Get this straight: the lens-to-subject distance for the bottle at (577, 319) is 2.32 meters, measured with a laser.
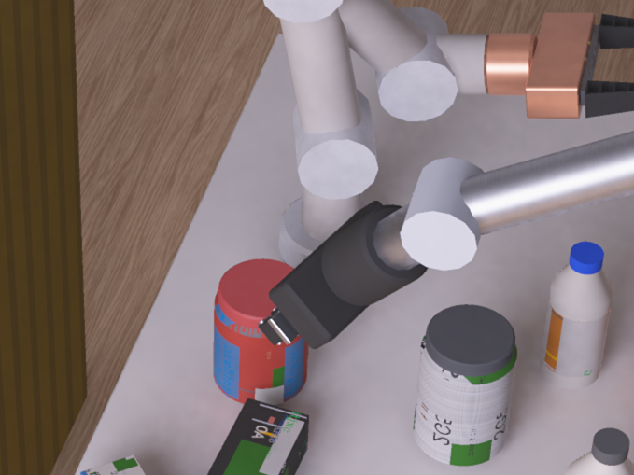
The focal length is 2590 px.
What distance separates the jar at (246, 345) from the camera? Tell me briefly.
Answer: It's 2.29 meters away.
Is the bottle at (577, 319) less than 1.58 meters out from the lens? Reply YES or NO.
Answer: NO.
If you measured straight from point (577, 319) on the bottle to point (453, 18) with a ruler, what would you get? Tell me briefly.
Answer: It comes to 1.56 meters.
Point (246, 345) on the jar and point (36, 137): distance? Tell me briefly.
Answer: Straight line: 0.58 meters.
